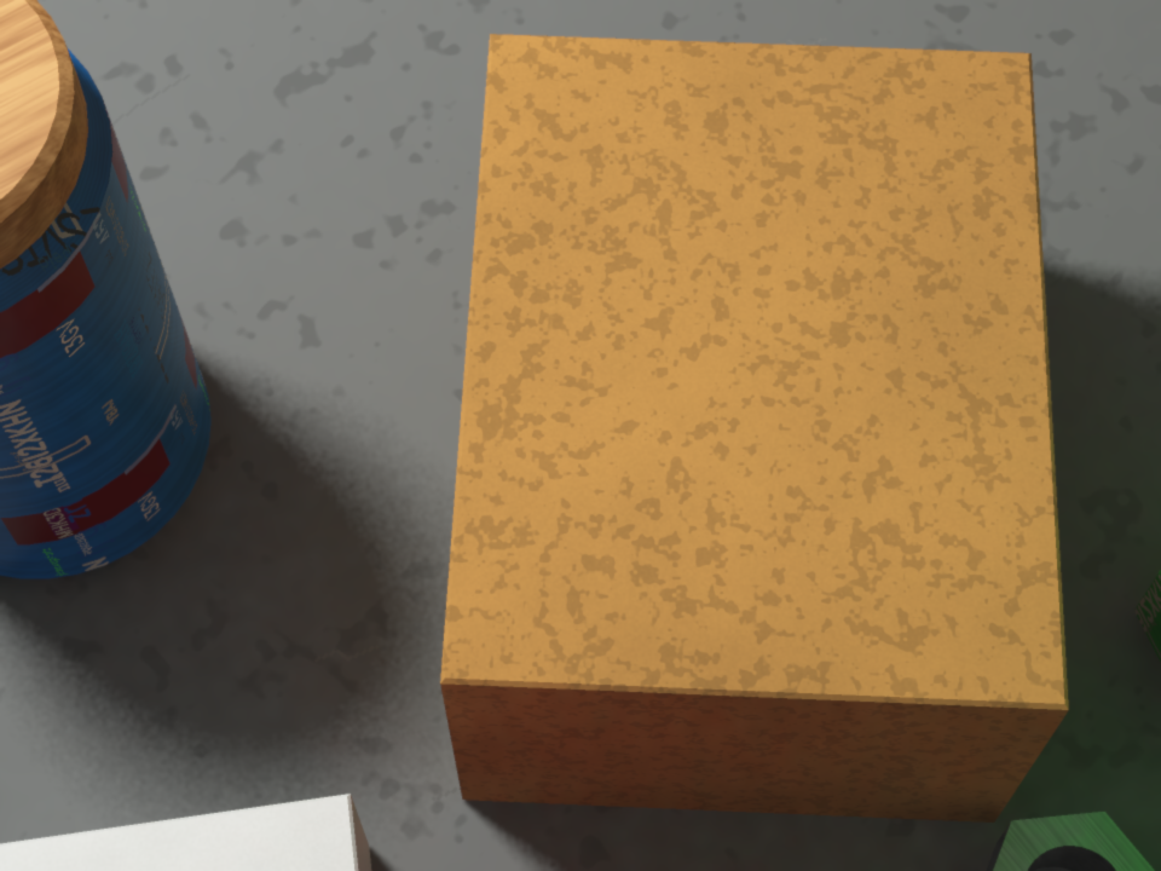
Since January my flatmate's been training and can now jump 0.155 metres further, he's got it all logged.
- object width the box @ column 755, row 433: 0.108 metres
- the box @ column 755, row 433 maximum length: 0.154 metres
